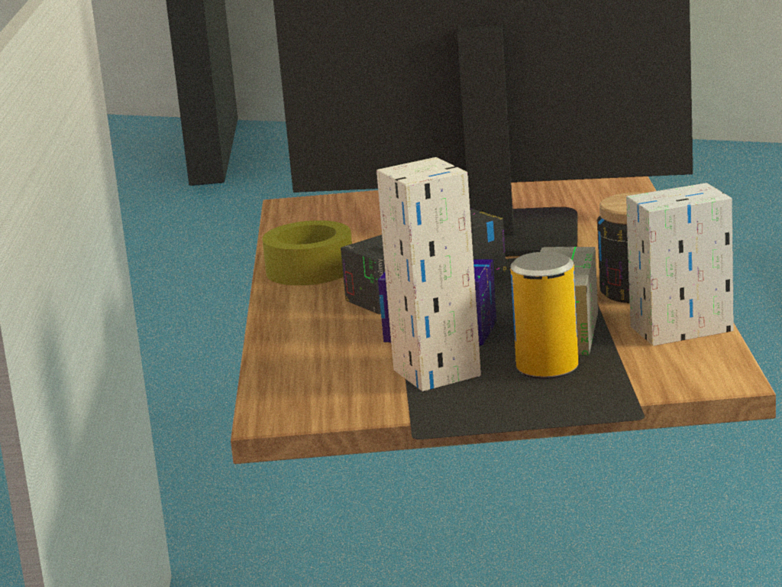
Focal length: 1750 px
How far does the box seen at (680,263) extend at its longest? 0.17 m
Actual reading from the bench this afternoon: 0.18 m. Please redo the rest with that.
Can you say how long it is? 0.18 m
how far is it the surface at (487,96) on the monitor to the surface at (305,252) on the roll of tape 0.33 m
